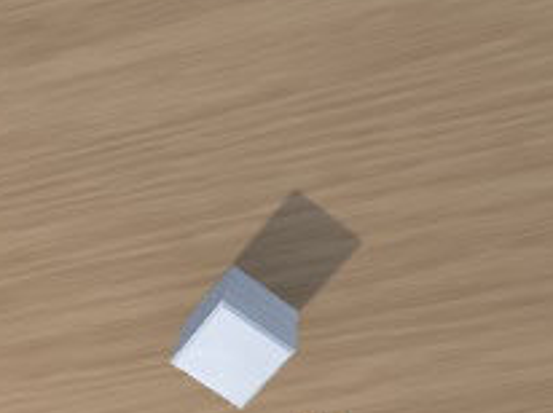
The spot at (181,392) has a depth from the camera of 30 cm.
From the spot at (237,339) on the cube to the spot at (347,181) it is 8 cm.
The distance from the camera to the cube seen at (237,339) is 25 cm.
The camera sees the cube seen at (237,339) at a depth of 25 cm.
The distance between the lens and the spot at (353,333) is 29 cm.
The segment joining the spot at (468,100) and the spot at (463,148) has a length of 2 cm.
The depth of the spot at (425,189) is 26 cm.
